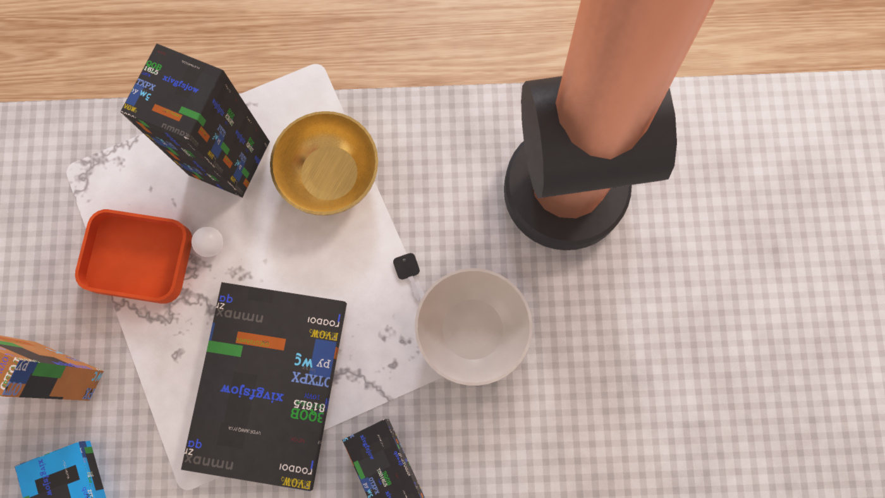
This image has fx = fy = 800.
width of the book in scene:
13.9 cm
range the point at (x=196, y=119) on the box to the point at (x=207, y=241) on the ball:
18.5 cm
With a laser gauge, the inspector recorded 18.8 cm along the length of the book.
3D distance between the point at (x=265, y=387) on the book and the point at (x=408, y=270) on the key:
18.6 cm
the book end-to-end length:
18.8 cm
